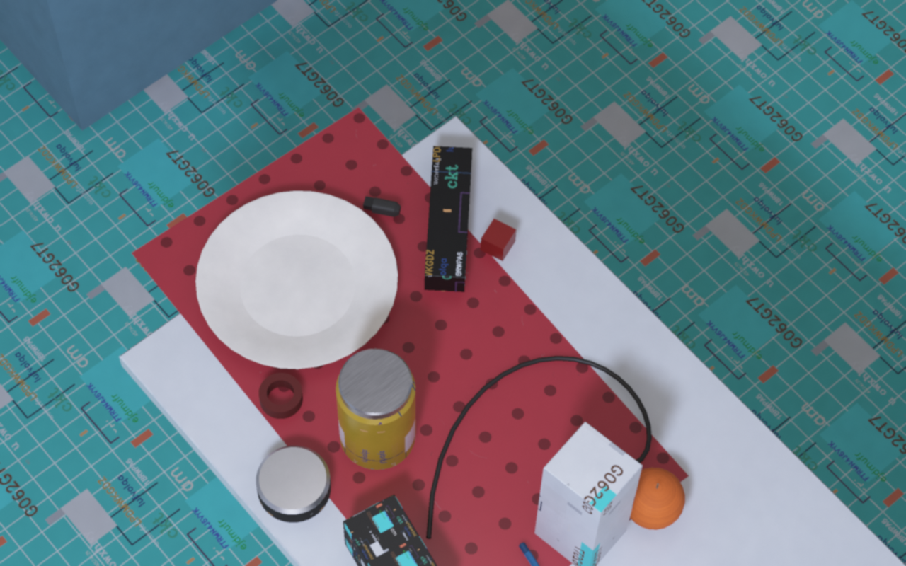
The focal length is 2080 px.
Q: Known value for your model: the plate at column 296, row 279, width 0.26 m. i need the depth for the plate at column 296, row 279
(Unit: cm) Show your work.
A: Real span ≈ 26.0 cm (as stated)
Edges: (196, 279), (396, 279)
Span in pixels = 396 - 196 = 200 px
Distance = focal length · real span / span in pixels = 2080 · 26.0 / 200 = 270.4 cm
